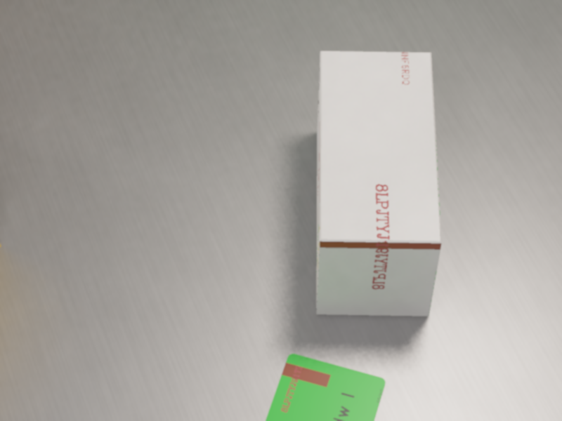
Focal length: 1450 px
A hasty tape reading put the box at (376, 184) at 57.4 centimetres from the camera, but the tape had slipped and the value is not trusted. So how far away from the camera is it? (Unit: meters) 0.748
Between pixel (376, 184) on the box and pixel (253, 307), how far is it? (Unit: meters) 0.102
